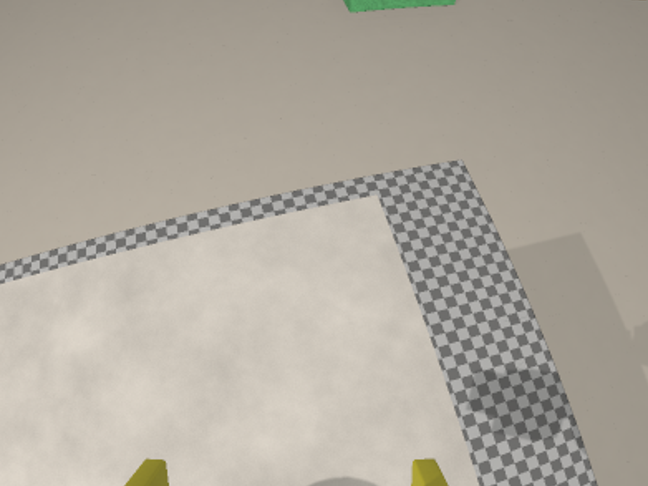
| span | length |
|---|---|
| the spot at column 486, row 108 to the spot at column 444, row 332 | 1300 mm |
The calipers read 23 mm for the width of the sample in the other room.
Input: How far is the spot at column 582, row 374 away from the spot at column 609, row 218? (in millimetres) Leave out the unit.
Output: 479
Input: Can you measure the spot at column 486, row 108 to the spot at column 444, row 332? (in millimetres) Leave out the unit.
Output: 1300
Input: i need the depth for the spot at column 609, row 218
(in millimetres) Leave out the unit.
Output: 1267
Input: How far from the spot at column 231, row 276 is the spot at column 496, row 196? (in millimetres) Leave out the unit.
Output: 1099
